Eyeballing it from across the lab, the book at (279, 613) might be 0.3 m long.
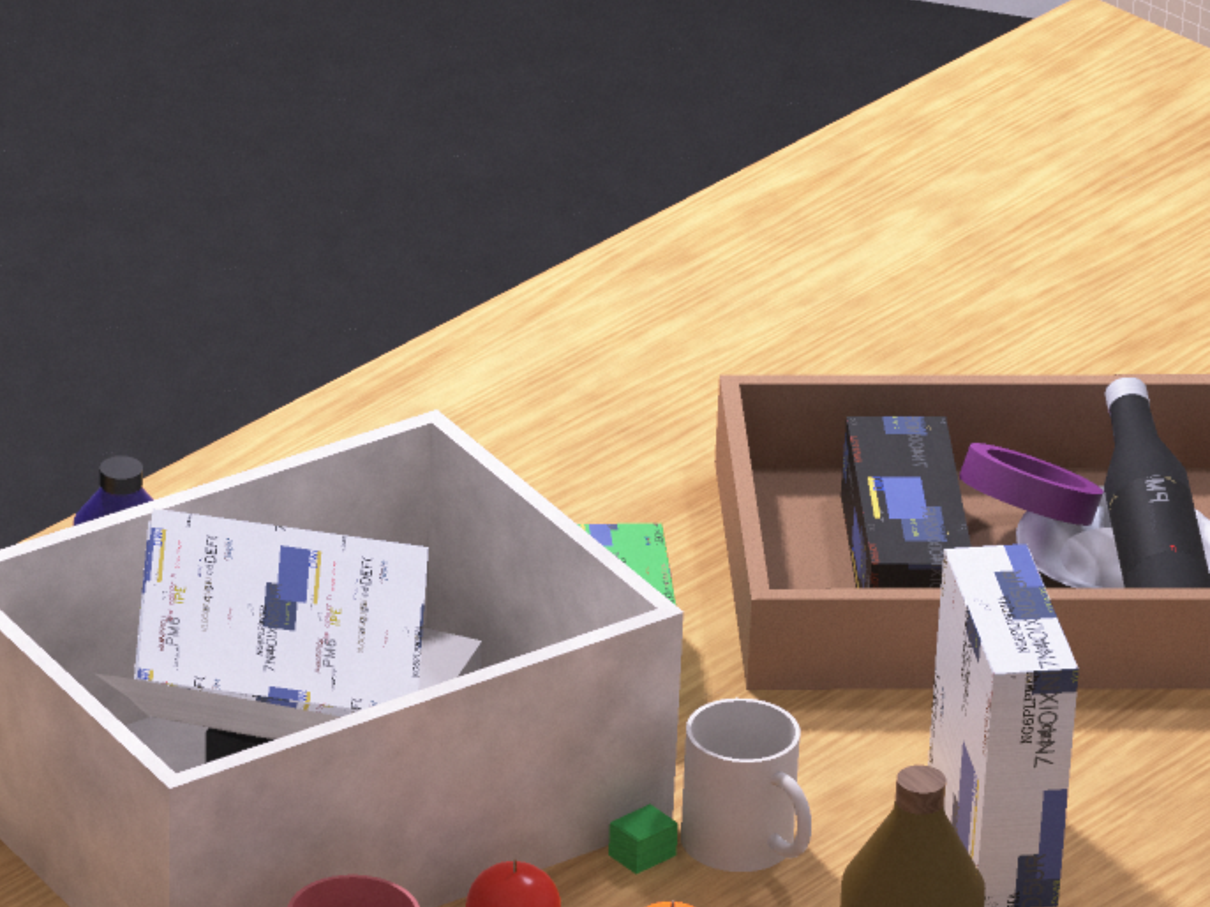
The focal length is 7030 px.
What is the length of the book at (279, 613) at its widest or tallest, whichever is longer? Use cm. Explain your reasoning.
Distance: about 467.8 cm
Edges: (141, 597), (421, 637)
Size in pixels = sqrt((421 - 141)^2 + (637 - 597)^2) = 283 px
Actual size = distance * size in pixels / focal length = 467.8 * 283 / 7030 = 18.8 cm
